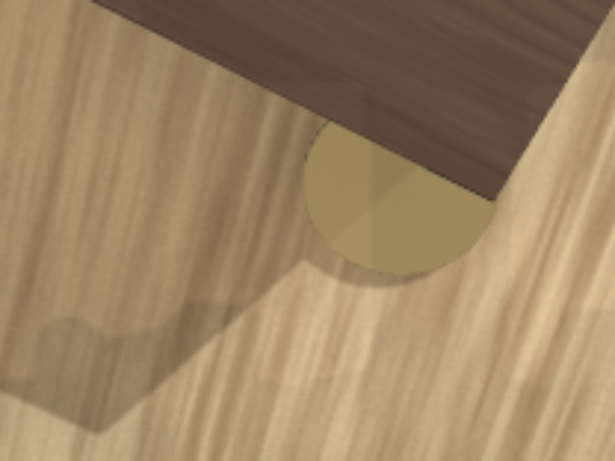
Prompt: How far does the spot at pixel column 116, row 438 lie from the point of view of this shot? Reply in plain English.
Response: I'd estimate 22.6 centimetres.

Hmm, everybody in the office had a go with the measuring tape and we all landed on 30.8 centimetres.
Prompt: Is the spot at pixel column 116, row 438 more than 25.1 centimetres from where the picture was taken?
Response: yep

